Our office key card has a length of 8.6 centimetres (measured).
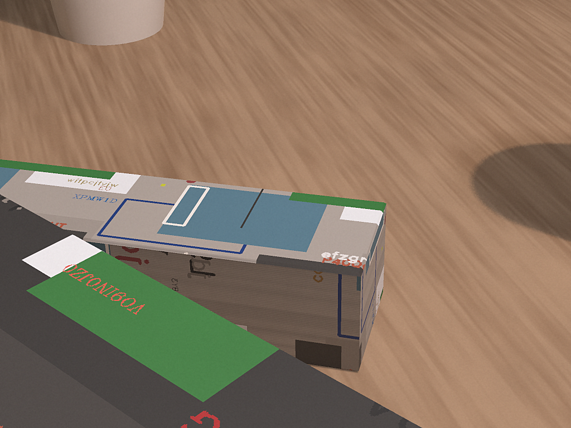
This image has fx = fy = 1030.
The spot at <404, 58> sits 55.5 centimetres from the camera.
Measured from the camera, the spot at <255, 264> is 31.8 centimetres away.
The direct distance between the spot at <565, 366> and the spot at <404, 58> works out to 26.2 centimetres.
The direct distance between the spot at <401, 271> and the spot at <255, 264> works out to 8 centimetres.
